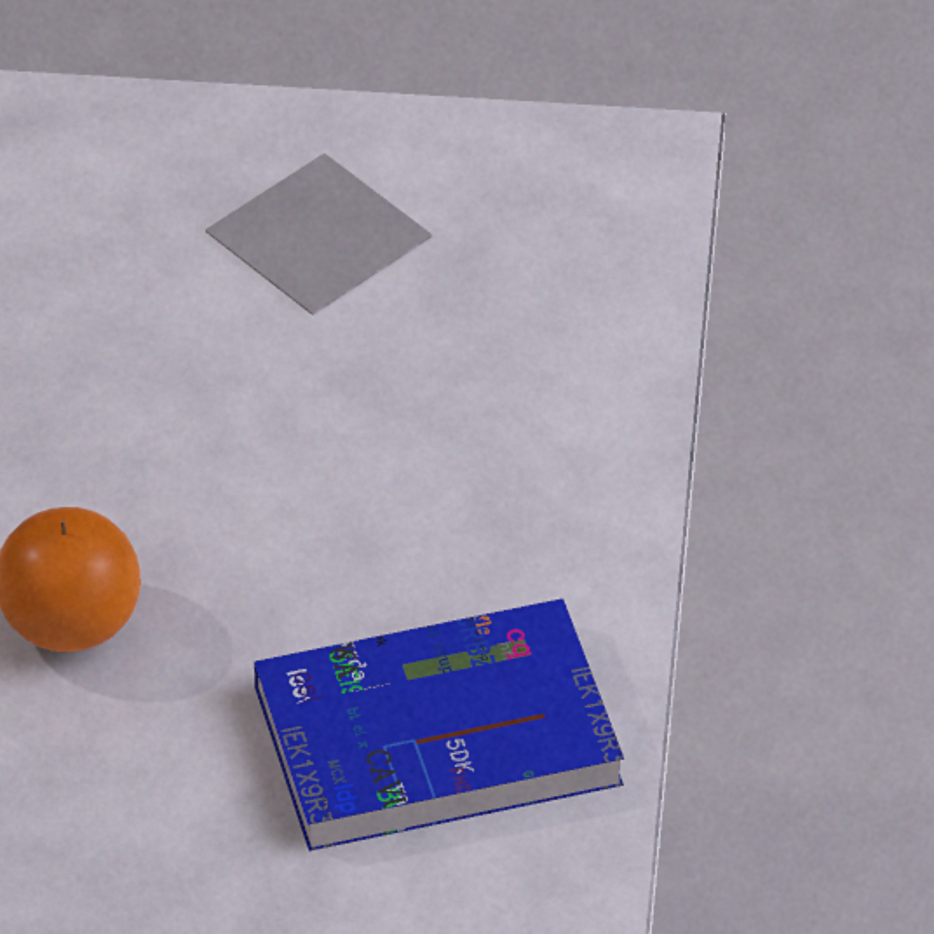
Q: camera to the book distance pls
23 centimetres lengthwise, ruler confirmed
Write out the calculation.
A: Physical size = 23.0 cm (given)
Opposite edges: (278, 757), (599, 690)
Apparent size = sqrt((599 - 278)^2 + (757 - 690)^2) = 328 px
Focal length ≈ 6290 px
Depth = focal length * physical size / apparent size = 6290 * 23.0 / 328 = 441.1 cm
